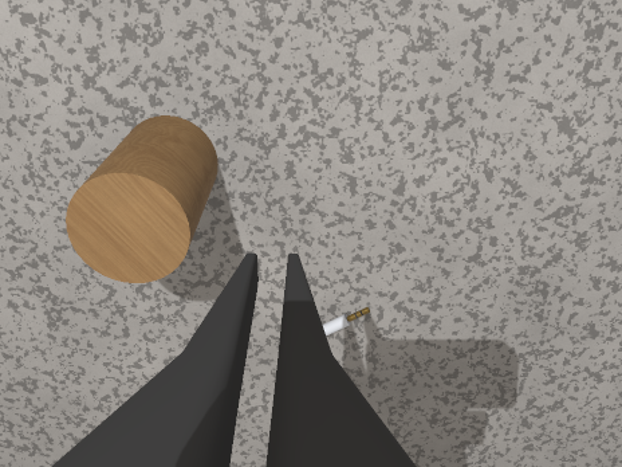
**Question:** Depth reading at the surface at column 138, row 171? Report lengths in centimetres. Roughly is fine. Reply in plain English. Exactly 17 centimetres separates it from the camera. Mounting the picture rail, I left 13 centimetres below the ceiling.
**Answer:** The scene depth at the surface at column 138, row 171 is 17 centimetres.

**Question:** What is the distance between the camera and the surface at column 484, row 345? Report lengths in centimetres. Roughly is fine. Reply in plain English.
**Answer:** The depth of the surface at column 484, row 345 is 27 centimetres.

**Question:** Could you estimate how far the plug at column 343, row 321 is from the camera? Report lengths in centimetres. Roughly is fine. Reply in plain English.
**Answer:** The z-distance from the camera to the plug at column 343, row 321 is 25 centimetres.

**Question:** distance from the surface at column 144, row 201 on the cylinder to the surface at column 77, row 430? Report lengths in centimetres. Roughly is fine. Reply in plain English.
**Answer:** The segment joining the surface at column 144, row 201 on the cylinder and the surface at column 77, row 430 has a length of 17 centimetres.

